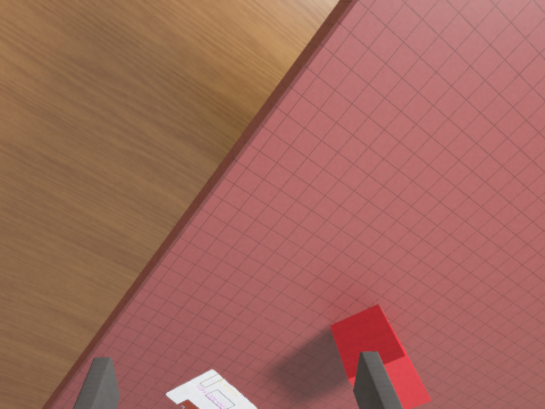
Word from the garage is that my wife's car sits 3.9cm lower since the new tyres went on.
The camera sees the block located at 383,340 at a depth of 27.7cm.
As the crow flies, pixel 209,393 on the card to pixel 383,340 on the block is 16.5cm.
